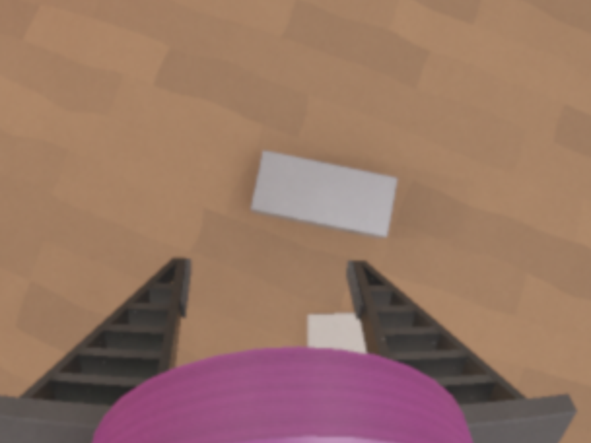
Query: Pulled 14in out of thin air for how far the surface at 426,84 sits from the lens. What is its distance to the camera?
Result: 17.8in
